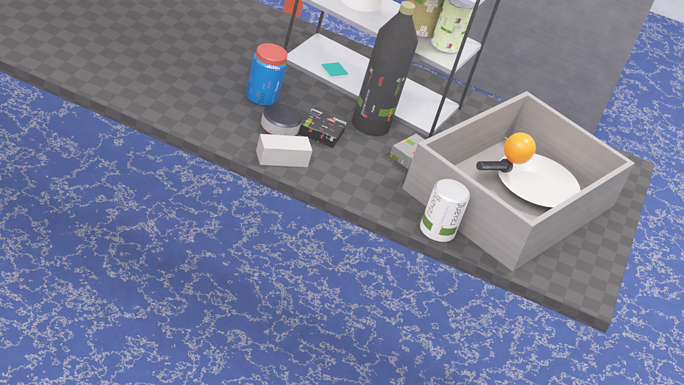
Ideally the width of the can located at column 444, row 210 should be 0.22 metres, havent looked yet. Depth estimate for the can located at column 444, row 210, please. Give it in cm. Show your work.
Physical span ~ 7.2 cm
Opposite edges: (427, 204), (462, 217)
Span in the image = sqrt((462 - 427)**2 + (217 - 204)**2) = 37 px
Focal length ~ 1210 px
Distance from the camera = focal length * physical span / span in the image = 1210 * 7.2 / 37 = 235.5 cm
